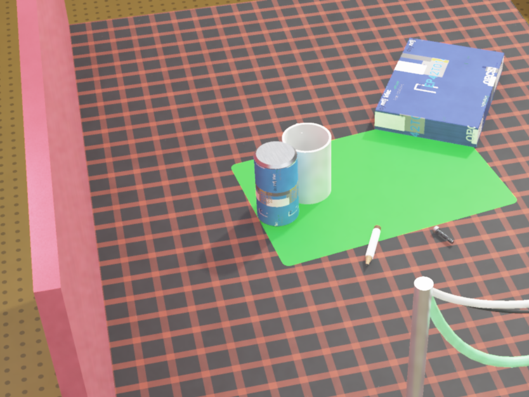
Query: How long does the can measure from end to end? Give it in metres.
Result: About 0.13 meters.
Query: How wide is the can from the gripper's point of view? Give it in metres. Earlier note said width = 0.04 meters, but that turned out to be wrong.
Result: About 0.06 meters.
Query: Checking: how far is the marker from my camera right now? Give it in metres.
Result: About 1.58 meters.
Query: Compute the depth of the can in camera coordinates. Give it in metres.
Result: About 1.57 meters.
